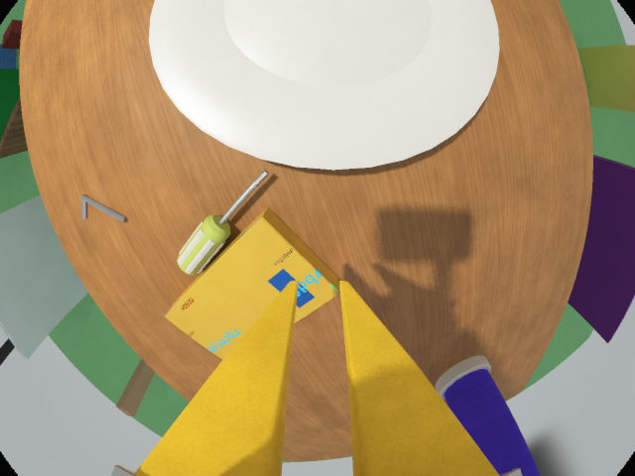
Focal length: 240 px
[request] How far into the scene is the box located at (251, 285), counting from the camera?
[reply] It's roughly 16.4 centimeters from the lens.
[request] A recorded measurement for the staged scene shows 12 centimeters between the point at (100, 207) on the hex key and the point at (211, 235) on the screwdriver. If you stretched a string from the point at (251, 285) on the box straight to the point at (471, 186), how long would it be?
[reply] It comes to 17.3 centimeters.
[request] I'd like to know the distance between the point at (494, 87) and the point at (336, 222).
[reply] I get 16.1 centimeters.
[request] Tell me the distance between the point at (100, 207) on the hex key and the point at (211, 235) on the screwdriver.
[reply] It comes to 12 centimeters.
